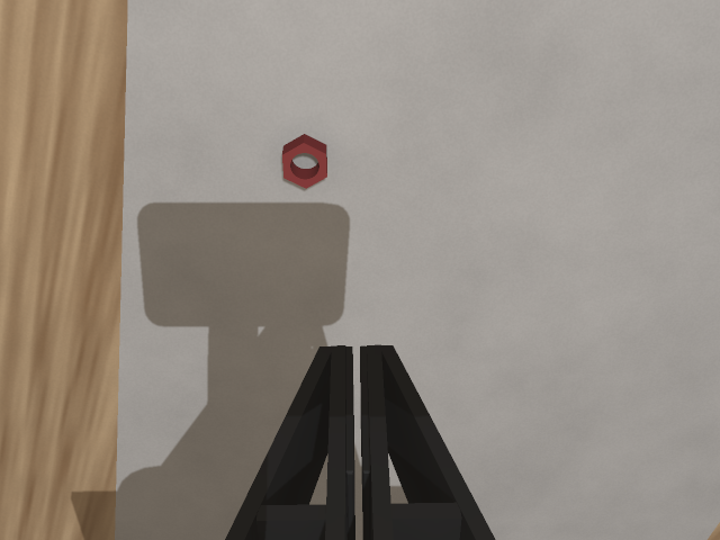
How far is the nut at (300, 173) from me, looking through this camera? 8.9 inches
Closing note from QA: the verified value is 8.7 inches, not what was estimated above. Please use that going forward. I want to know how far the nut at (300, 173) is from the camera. 8.7 inches
